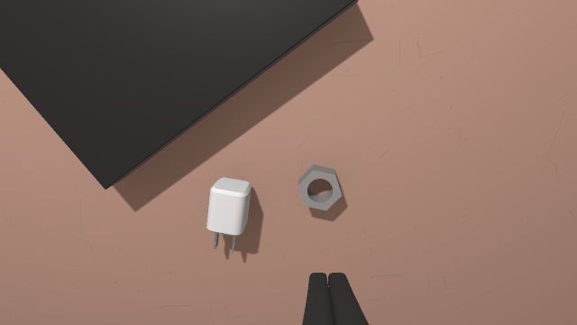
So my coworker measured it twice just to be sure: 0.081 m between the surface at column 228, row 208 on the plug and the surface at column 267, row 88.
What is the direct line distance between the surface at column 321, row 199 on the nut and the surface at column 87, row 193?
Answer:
0.17 m
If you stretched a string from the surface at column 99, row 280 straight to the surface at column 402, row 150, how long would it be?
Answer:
I get 0.248 m.
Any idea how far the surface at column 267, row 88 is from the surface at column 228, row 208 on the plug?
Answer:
You said it's 0.081 m.
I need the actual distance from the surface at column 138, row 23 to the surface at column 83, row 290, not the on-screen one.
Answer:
It comes to 0.212 m.
